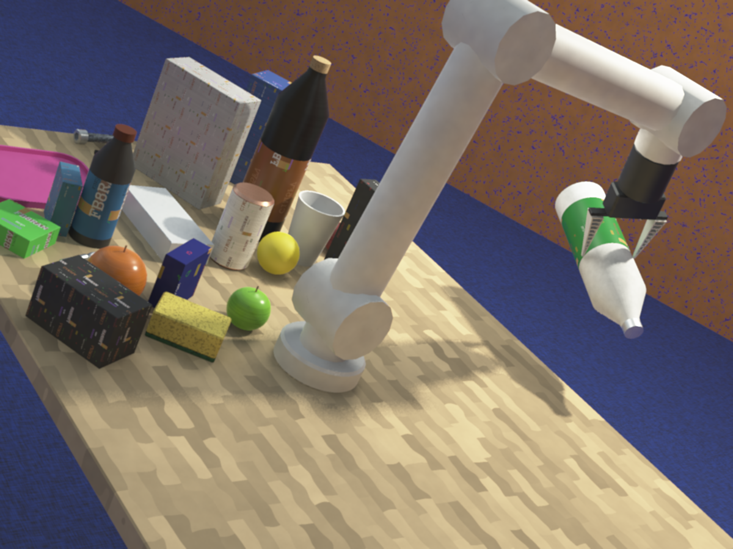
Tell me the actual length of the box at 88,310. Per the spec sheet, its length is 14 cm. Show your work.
Actual size = 14.0 cm (your figure)
So the length is 14.0 cm.
